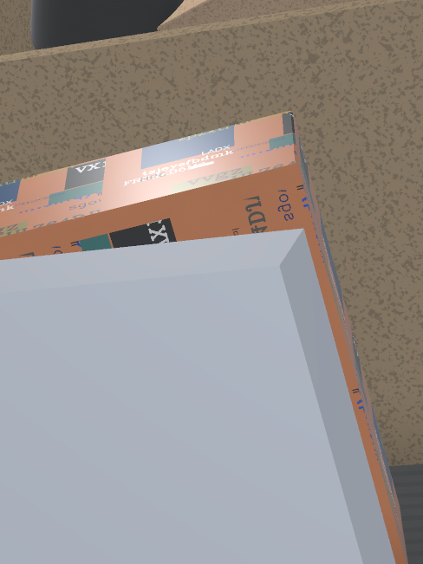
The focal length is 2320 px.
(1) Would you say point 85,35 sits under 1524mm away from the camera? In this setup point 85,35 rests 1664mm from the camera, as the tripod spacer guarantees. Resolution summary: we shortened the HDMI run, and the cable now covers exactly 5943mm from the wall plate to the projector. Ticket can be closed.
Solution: No
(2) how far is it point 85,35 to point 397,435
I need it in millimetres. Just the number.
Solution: 460
